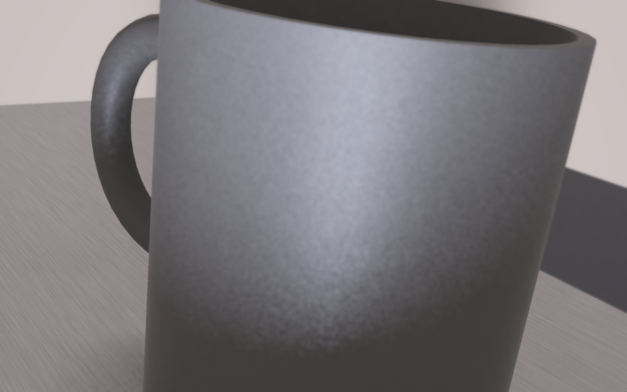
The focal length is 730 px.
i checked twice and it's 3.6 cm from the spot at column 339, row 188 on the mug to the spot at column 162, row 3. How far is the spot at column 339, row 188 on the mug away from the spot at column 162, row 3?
3.6 cm
